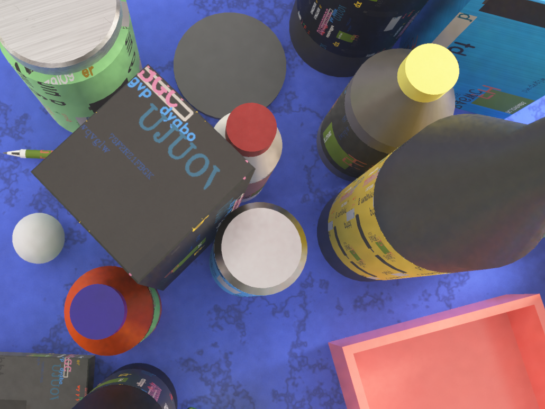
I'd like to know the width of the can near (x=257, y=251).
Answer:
5.3 cm
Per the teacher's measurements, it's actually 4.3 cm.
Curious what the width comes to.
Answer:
4.3 cm
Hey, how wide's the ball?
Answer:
3 cm
